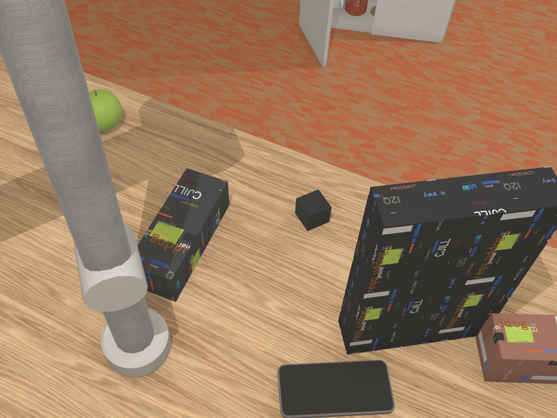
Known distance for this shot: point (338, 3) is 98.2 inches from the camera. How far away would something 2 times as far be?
196.4 inches.
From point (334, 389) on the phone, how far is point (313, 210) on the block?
Approx. 10.3 inches.
